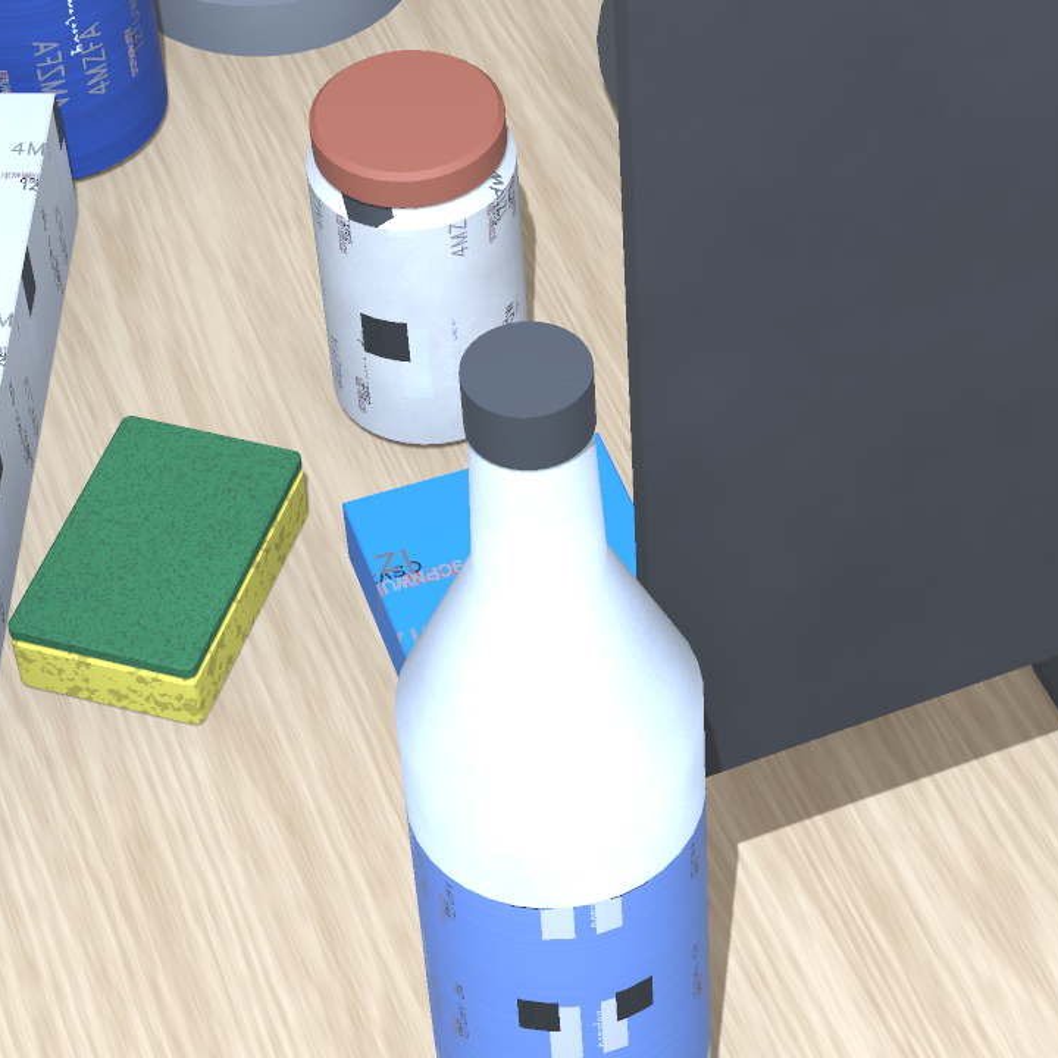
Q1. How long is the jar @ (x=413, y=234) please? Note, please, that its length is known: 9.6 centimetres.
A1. 9.6 centimetres.

